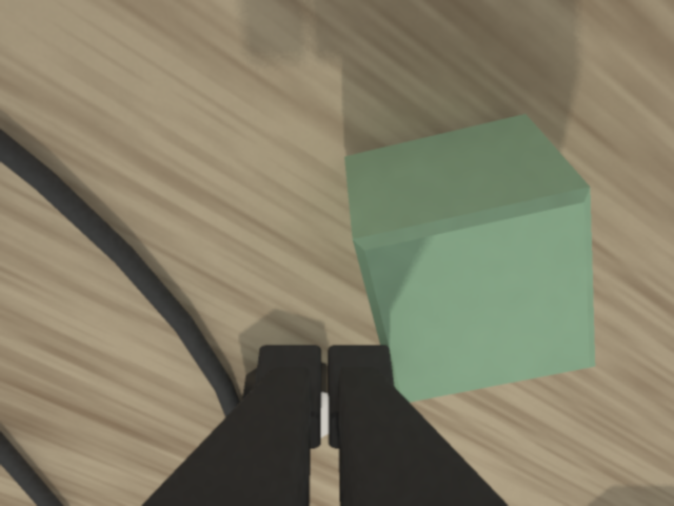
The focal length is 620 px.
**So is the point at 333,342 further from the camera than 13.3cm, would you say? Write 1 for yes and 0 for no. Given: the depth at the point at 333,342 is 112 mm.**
0

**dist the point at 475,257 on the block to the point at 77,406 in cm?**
8.6

